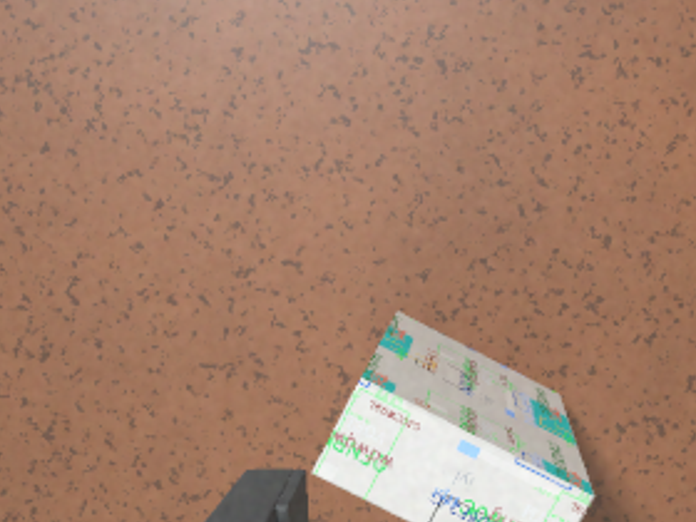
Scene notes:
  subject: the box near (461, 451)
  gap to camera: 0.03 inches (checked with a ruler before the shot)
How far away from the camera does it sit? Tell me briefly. That 0.03 inches doesn't fit this picture. I'd estimate 8.2 inches.
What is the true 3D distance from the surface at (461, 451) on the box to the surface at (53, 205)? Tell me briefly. The distance is about 7.3 inches.
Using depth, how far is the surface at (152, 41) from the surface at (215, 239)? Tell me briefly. It comes to 2.9 inches.
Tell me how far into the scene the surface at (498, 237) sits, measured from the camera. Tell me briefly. Roughly 11.6 inches from the viewpoint.
